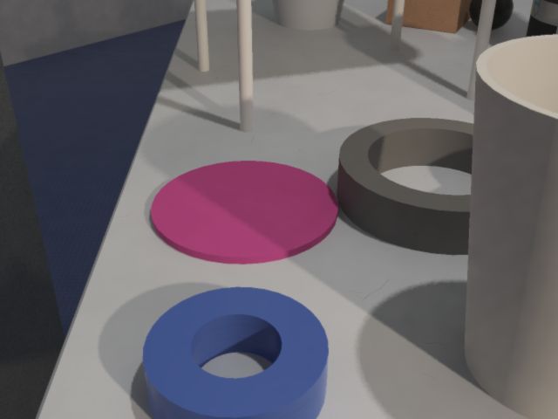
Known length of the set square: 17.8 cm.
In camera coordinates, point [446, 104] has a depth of 46.6 cm.
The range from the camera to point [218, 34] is 61 cm.
